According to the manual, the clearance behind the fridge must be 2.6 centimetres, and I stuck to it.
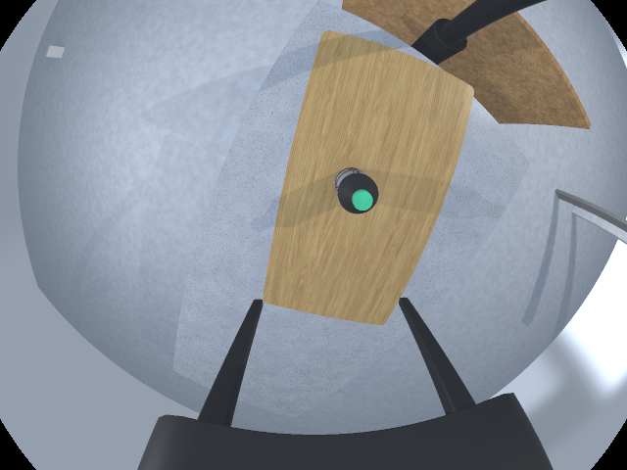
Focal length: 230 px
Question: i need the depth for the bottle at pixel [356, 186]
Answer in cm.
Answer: 34.3 centimetres

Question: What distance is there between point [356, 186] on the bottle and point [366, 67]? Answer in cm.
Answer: 27.1 centimetres

